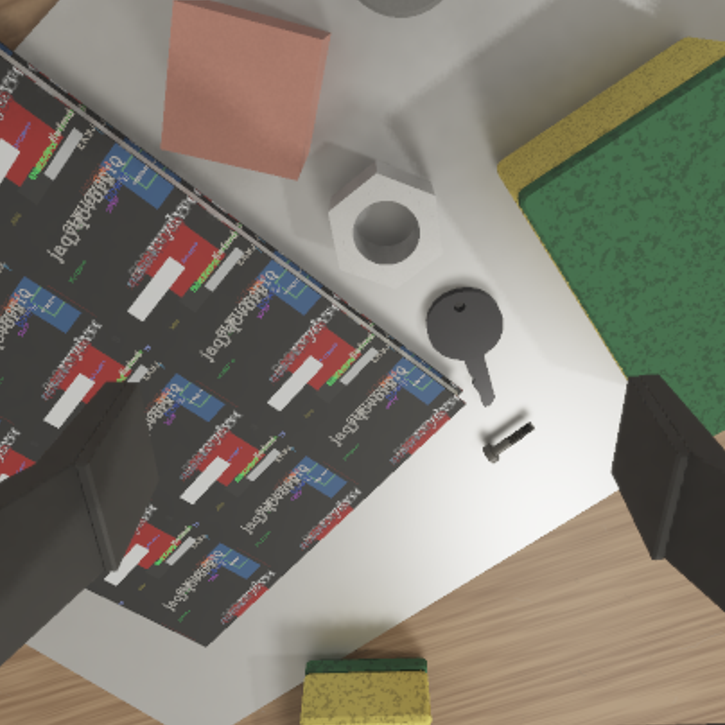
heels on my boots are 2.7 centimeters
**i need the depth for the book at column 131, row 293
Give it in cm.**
roughly 21.4 centimetres

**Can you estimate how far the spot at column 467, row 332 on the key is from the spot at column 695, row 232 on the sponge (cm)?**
roughly 8.2 centimetres

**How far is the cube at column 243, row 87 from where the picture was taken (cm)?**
roughly 15.7 centimetres

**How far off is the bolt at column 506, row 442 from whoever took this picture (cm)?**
roughly 24.7 centimetres

